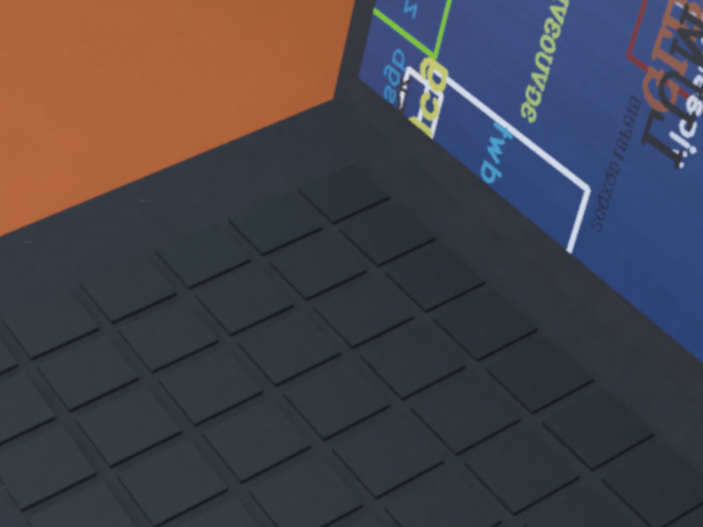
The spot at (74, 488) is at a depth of 33 cm.
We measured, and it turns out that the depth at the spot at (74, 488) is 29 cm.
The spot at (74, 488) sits 29 cm from the camera.
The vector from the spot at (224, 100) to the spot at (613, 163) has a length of 12 cm.
